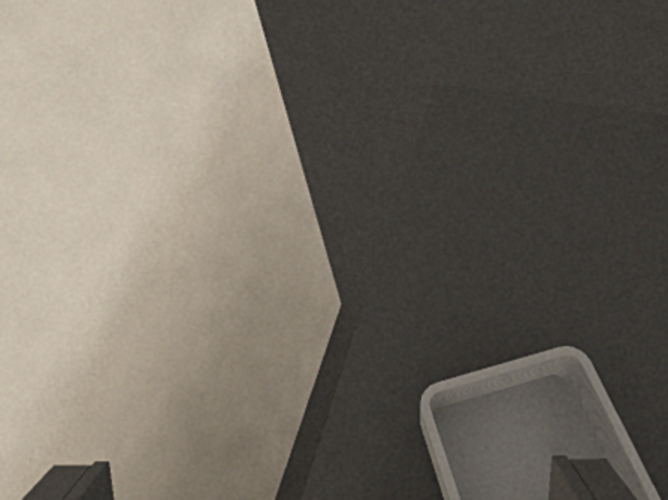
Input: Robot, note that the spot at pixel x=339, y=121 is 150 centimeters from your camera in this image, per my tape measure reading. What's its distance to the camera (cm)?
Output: 150 centimeters
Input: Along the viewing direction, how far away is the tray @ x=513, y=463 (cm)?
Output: 38 centimeters
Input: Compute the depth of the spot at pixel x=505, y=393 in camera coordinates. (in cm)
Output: 40 centimeters
